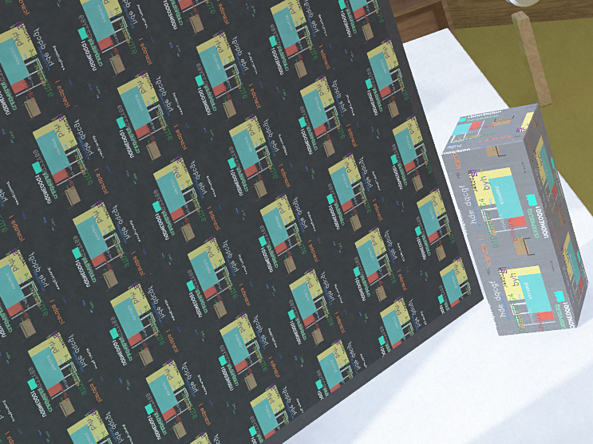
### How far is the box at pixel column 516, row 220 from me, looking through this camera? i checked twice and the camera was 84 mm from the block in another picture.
1082 mm

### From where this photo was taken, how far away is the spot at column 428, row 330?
977 mm

